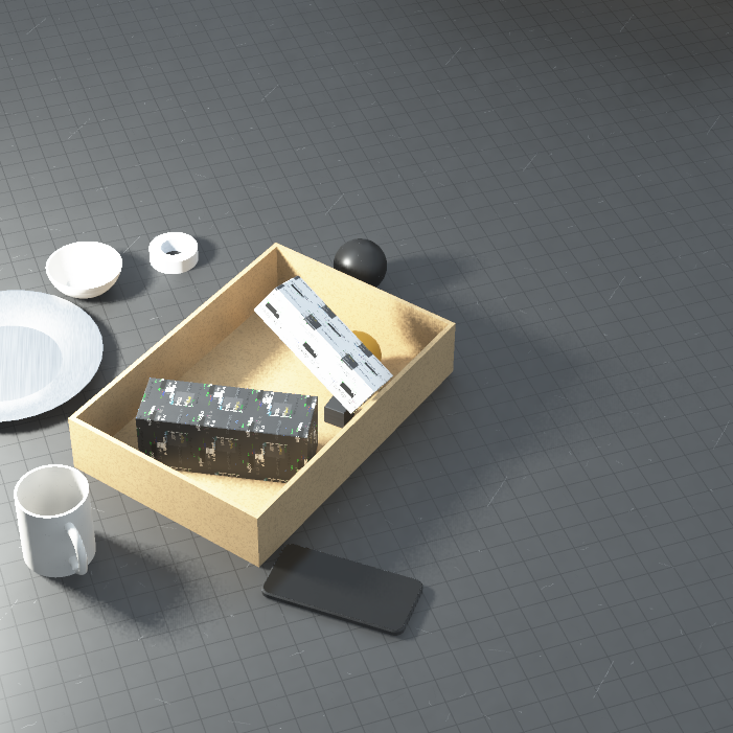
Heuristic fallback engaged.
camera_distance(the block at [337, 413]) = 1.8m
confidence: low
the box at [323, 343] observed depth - 2.13m
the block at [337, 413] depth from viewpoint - 2.19m
